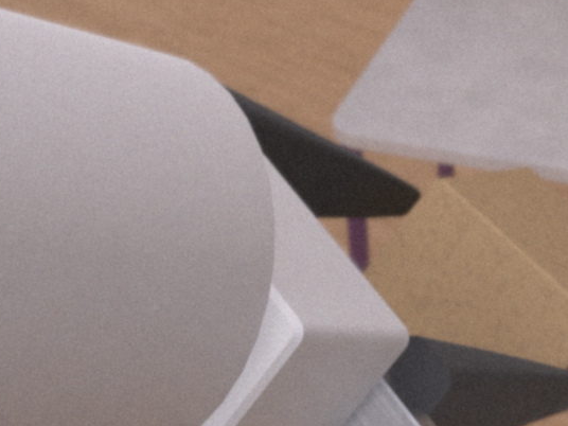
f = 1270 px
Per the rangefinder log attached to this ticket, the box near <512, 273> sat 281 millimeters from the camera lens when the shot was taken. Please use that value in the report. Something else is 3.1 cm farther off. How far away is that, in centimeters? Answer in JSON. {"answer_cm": 31.2}
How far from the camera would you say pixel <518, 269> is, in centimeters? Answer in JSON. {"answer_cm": 28}
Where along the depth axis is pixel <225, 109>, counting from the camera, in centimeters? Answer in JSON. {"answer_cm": 19.8}
